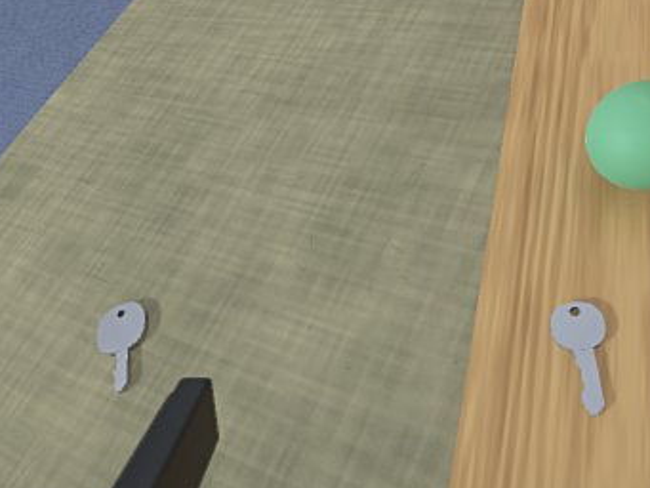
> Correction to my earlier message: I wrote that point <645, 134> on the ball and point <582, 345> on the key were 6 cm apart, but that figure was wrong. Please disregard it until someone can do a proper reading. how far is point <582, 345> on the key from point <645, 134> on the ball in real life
A straight line from point <645, 134> on the ball to point <582, 345> on the key would be 8 cm long.
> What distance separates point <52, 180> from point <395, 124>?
A straight line from point <52, 180> to point <395, 124> would be 21 cm long.
